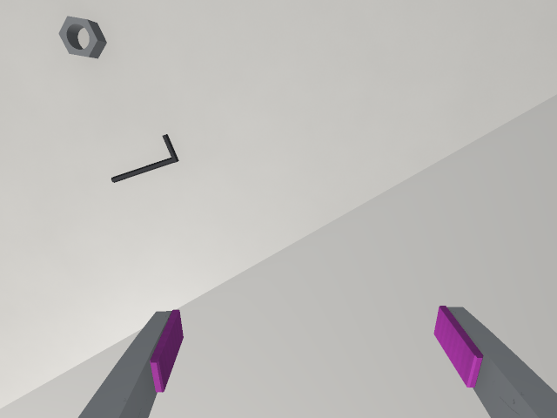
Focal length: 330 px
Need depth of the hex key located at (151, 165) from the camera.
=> 21.7 centimeters
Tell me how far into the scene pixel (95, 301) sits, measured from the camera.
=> 25.9 centimeters
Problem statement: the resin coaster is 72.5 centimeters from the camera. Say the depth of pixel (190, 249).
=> 23.9 centimeters
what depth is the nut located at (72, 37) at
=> 19.2 centimeters
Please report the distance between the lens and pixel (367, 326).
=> 25.4 centimeters
